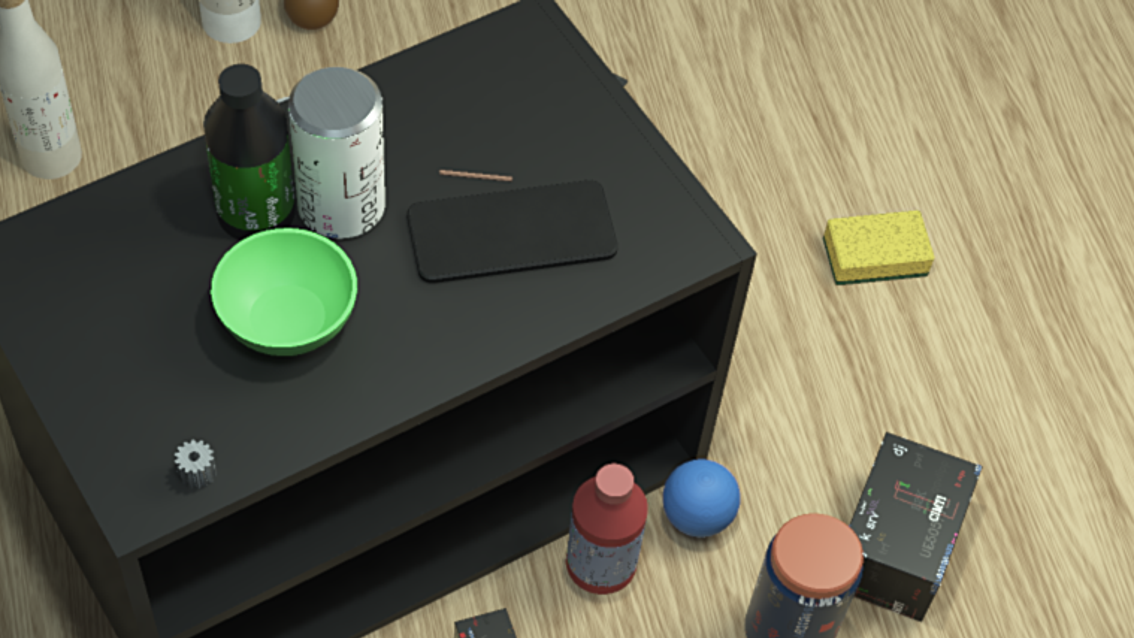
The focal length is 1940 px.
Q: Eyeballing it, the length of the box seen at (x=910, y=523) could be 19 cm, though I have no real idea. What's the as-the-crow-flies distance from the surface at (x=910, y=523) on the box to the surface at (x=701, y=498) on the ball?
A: Approximately 17 cm.
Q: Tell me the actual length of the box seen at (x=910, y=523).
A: Approximately 14 cm.
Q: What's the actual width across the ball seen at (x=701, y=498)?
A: Approximately 6 cm.
